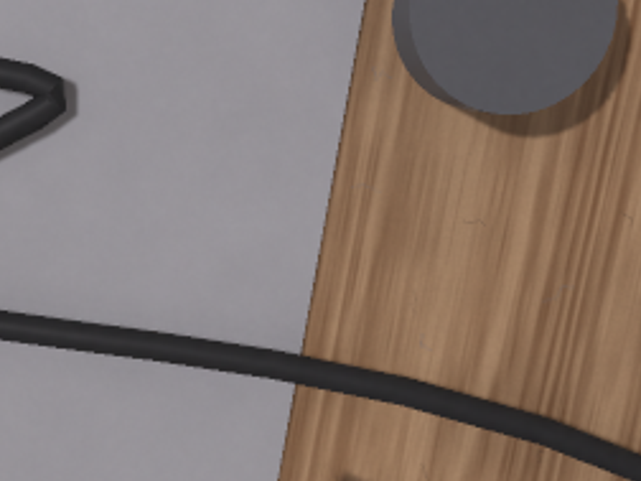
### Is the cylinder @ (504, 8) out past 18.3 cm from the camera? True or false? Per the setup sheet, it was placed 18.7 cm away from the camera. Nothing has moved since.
True

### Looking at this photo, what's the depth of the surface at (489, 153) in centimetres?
~21.4 cm

